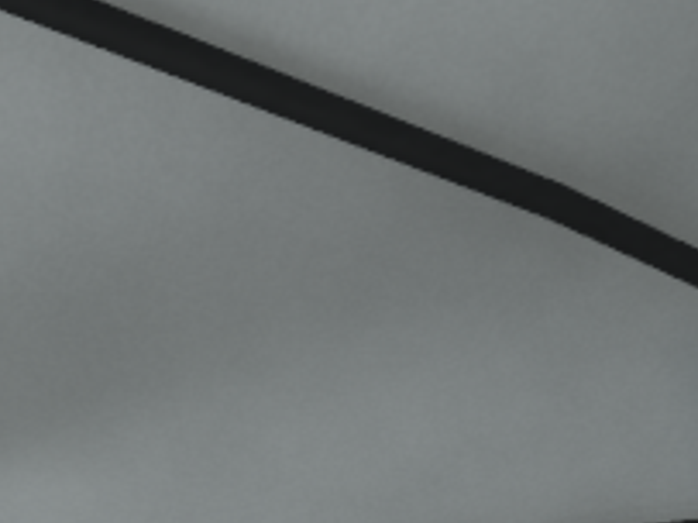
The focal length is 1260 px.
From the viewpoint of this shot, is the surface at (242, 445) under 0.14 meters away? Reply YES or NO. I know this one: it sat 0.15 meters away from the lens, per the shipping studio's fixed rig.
NO.

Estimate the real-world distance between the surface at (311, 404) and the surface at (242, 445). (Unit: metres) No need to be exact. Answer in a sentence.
A string stretched from the surface at (311, 404) to the surface at (242, 445) would measure 0.01 meters.

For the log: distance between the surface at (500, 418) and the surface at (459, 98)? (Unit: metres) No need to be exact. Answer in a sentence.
Measured in 3D, the distance from the surface at (500, 418) to the surface at (459, 98) is 0.05 meters.

